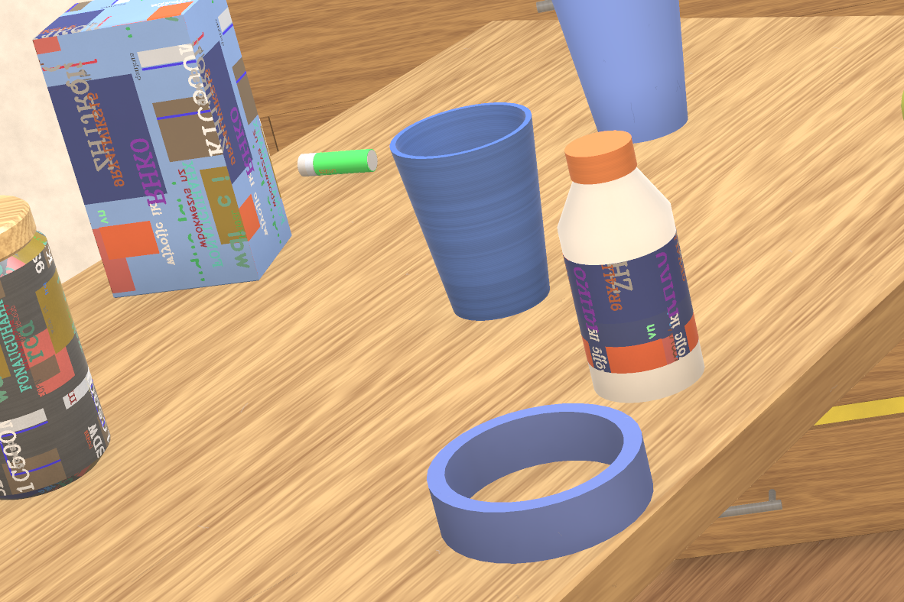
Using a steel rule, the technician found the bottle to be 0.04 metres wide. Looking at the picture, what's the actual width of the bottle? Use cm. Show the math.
Physical size ≈ 4.0 cm, as given
Answer: 4.0 cm
